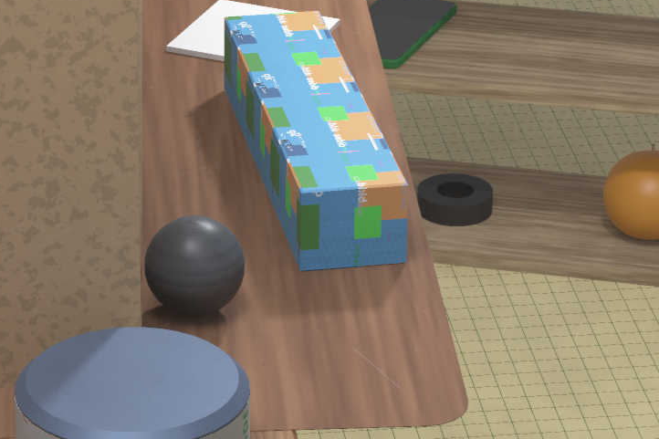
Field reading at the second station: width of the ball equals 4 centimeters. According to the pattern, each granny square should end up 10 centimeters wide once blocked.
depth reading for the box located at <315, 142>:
134 centimeters
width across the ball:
4 centimeters
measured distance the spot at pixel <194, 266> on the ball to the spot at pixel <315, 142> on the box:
11 centimeters
